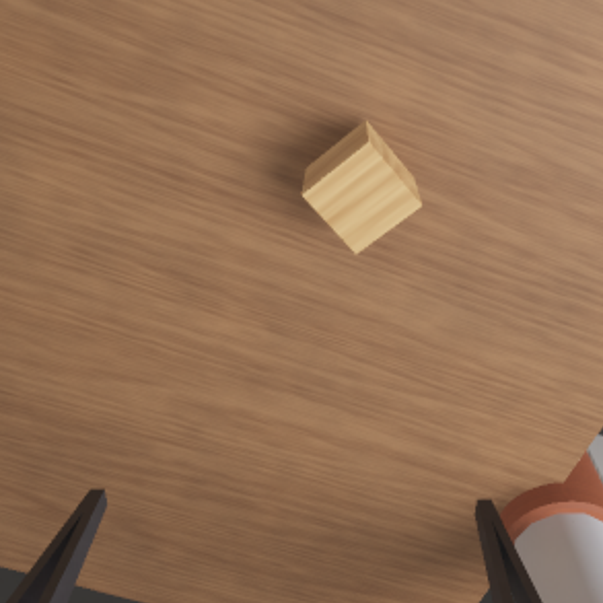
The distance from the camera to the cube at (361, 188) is 30.7 cm.
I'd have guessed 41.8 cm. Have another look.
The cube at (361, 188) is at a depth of 30.7 cm.
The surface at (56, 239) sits 38.3 cm from the camera.
